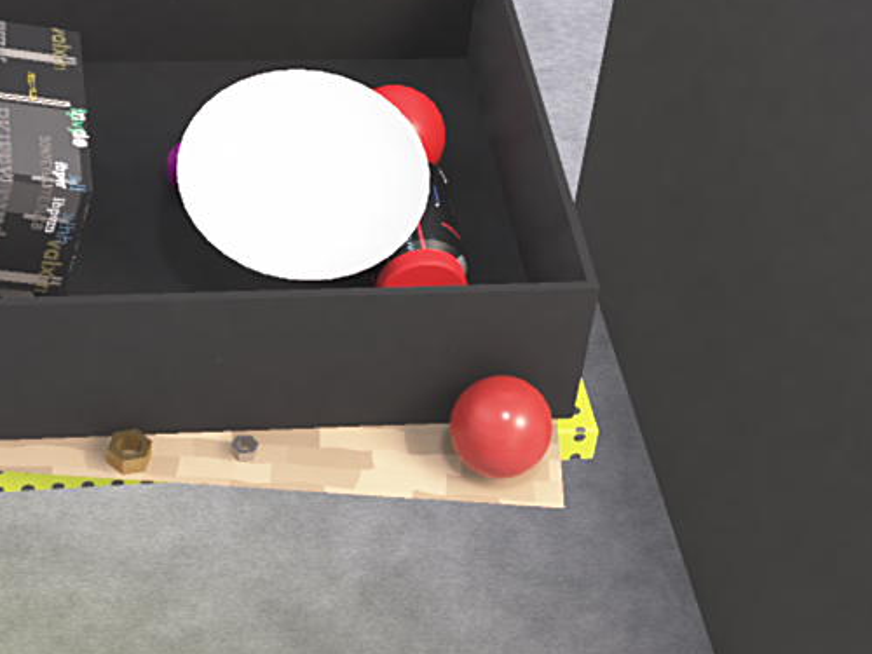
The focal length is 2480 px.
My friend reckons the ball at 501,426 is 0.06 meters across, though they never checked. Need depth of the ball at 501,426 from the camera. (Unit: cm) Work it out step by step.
Actual size ~ 6.5 cm
Endpoints: (455, 404), (546, 449)
Apparent size = sqrt((546 - 455)**2 + (449 - 404)**2) = 102 px
Depth = focal length * actual size / apparent size = 2480 * 6.5 / 102 = 158.0 cm
